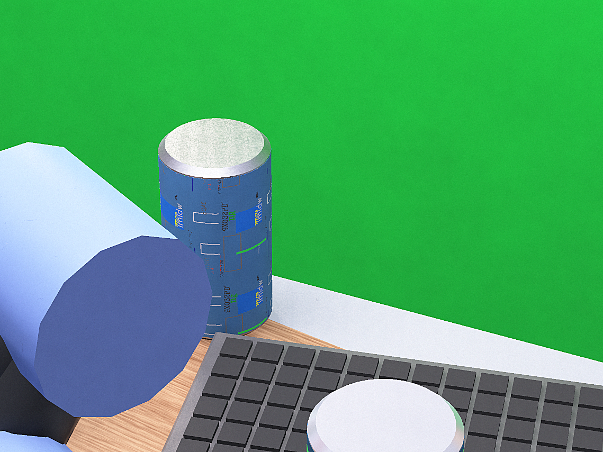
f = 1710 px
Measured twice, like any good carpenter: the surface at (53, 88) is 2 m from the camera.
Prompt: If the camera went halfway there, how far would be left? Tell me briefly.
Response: It works out to 1 m.

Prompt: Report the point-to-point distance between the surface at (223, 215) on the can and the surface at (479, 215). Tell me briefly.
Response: Straight line: 0.56 m.

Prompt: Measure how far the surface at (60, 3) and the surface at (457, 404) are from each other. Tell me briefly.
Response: It comes to 0.837 m.

